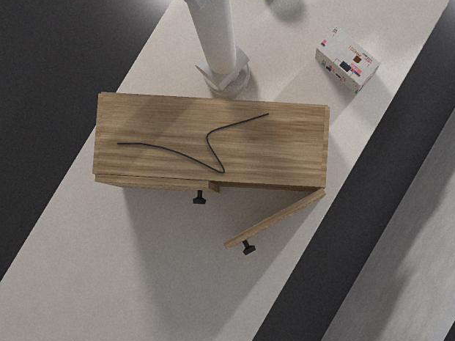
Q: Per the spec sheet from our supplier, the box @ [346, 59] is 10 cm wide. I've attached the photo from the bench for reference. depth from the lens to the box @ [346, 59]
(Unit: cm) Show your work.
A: Actual size = 10.0 cm (from the question)
Opposite edges: (333, 74), (359, 45)
Size in pixels = sqrt((359 - 333)^2 + (74 - 45)^2) = 39 px
Focal length: about 610 px
Depth = focal length * actual size / size in pixels = 610 * 10.0 / 39 = 156.4 cm
